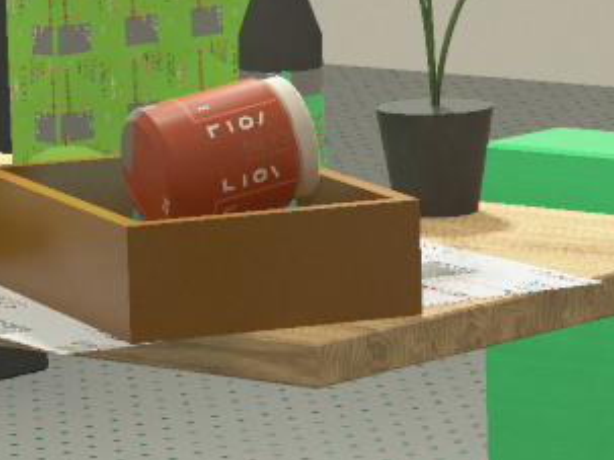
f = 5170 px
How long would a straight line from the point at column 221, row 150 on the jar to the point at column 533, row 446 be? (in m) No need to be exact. Approximately 1.7 metres.
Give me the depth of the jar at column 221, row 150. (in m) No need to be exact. Approximately 3.3 metres.
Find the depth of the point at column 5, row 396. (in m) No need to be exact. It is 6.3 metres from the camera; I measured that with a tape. 6.3 metres.
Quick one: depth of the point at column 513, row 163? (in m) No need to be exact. Approximately 4.9 metres.
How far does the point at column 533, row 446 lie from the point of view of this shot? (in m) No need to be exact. Approximately 5 metres.
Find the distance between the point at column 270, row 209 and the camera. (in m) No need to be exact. Approximately 3.4 metres.
